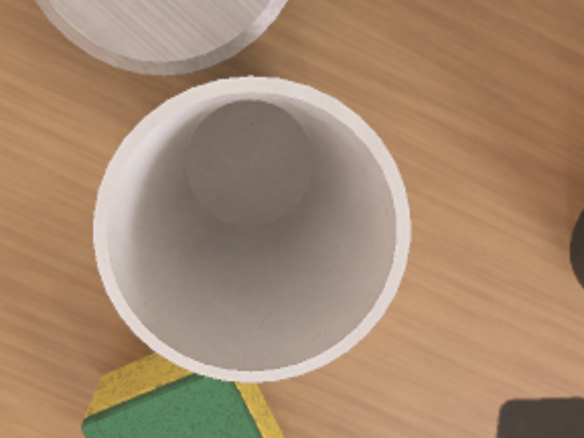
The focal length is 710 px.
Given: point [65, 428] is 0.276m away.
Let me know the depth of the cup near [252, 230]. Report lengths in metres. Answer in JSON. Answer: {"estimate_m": 0.252}
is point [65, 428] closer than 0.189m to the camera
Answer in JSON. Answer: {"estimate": false}
